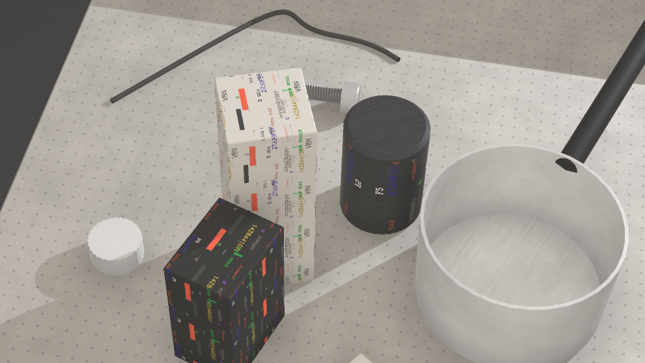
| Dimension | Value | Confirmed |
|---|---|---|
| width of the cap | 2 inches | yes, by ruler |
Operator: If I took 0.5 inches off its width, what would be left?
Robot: 1.5 inches
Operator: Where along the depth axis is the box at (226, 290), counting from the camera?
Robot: 42.5 inches
